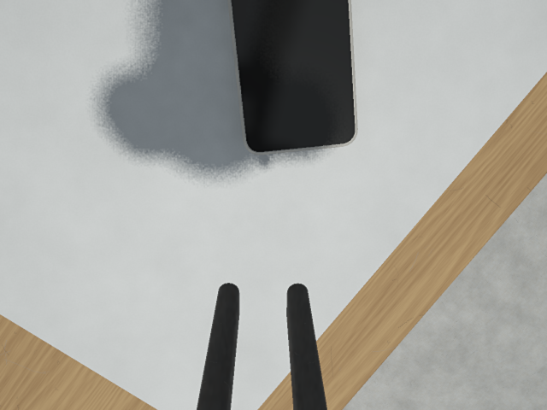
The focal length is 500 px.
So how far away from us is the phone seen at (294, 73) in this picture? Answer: ~283 mm
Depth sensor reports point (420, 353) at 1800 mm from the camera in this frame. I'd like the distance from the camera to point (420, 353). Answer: 1800 mm
